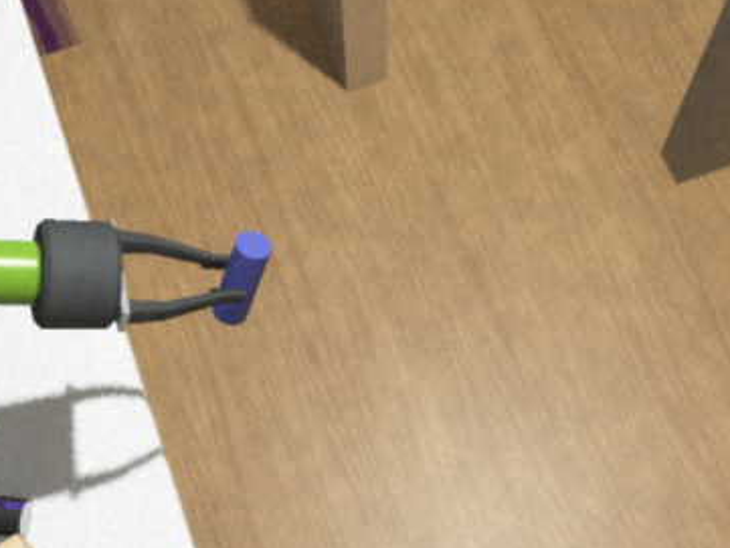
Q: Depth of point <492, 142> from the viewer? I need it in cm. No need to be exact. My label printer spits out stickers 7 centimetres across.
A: ~226 centimetres
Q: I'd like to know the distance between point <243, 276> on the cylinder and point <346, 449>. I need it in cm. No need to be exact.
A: ~115 centimetres
